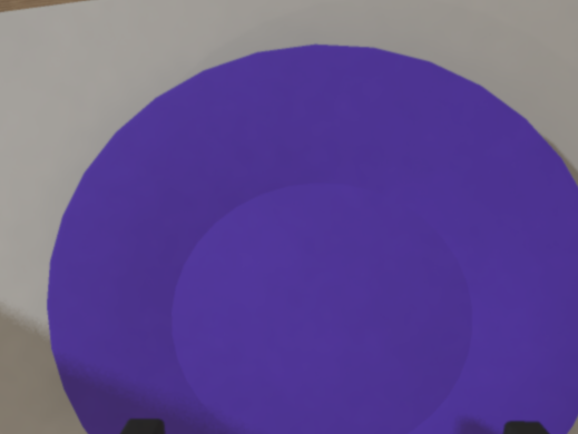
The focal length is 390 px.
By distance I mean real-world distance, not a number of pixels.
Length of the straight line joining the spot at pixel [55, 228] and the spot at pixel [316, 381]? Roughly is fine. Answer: Around 16 centimeters.
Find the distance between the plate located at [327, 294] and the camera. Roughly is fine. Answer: Estimated at 20 centimeters.
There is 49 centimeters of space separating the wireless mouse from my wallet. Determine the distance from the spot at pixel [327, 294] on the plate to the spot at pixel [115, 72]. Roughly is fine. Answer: Just about 14 centimeters.
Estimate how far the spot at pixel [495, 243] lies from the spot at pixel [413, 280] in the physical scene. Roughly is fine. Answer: About 4 centimeters.
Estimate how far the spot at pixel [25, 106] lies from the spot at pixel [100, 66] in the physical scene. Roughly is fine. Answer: Close to 4 centimeters.
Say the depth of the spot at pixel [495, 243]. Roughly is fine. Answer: 18 centimeters or so.
